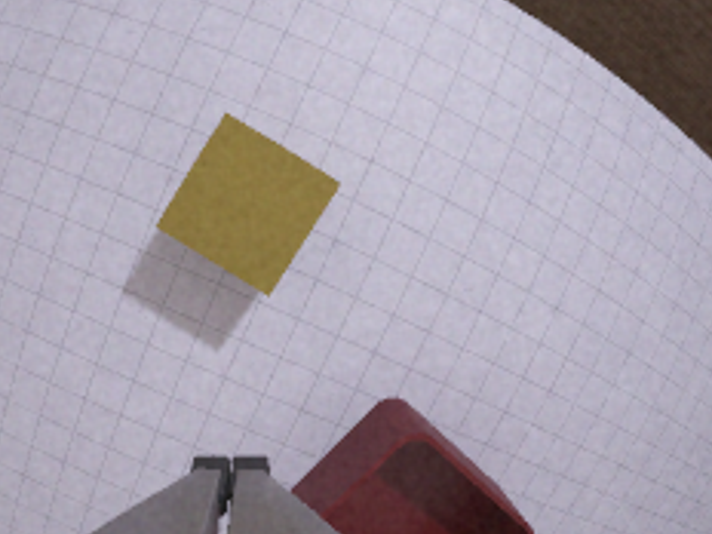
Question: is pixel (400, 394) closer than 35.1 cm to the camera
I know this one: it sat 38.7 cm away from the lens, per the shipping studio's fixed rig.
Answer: No.

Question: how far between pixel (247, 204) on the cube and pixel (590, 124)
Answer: 29 cm.

